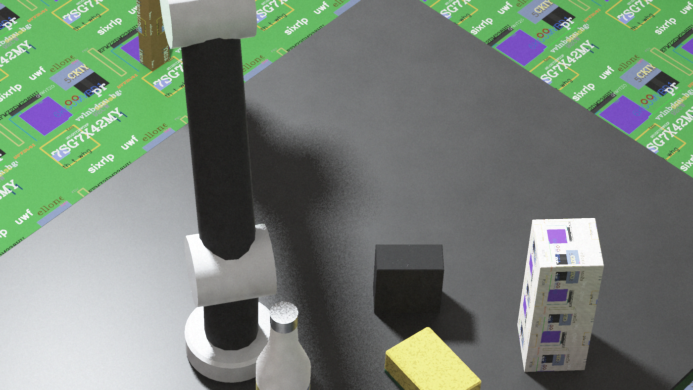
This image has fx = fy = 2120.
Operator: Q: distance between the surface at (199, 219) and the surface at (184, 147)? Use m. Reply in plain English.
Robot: Close to 0.4 meters.
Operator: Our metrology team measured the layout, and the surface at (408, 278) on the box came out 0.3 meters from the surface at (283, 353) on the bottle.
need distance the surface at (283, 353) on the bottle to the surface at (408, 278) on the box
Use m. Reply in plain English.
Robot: You said it's 0.3 meters.
